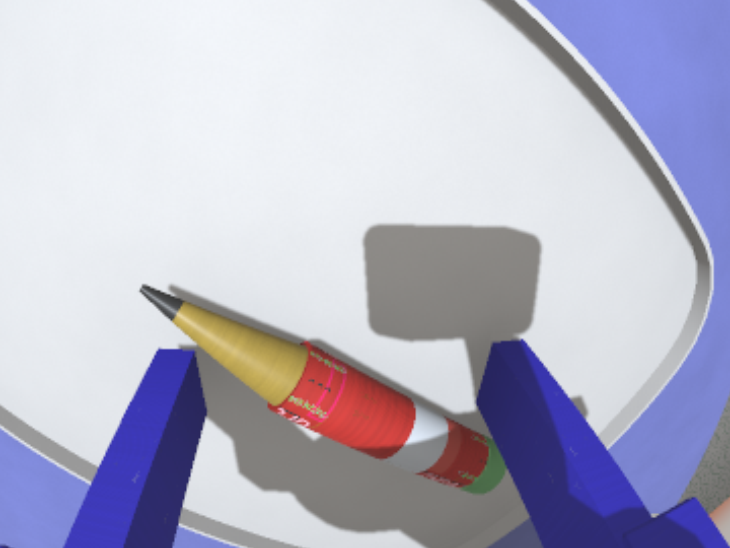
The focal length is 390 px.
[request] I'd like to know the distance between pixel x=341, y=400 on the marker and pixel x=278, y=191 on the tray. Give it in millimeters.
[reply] 48
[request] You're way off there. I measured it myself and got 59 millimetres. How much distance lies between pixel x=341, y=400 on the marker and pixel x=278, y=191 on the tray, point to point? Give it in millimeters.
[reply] 59
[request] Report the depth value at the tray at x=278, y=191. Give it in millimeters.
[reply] 100
